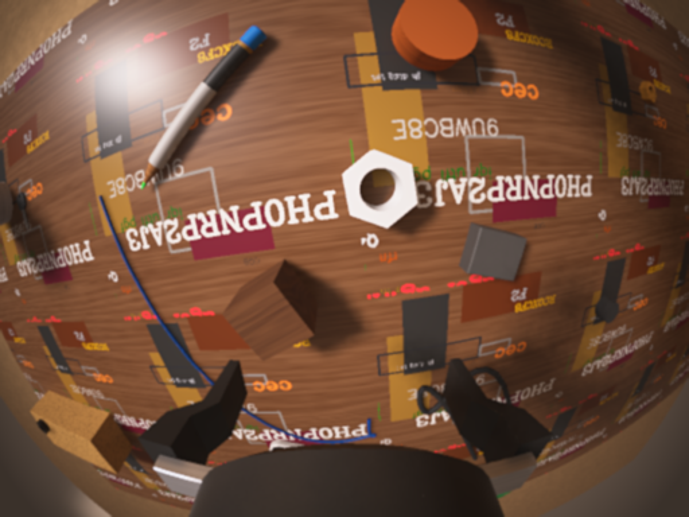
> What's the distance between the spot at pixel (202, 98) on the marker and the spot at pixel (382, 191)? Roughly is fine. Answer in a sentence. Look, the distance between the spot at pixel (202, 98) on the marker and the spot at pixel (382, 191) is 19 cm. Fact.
The distance from the spot at pixel (202, 98) on the marker to the spot at pixel (382, 191) is 19 cm.
